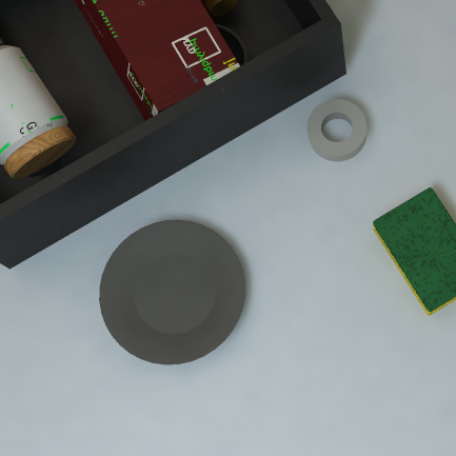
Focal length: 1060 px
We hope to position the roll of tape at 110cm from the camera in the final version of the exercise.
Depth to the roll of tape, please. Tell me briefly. Somewhere near 108.2cm.
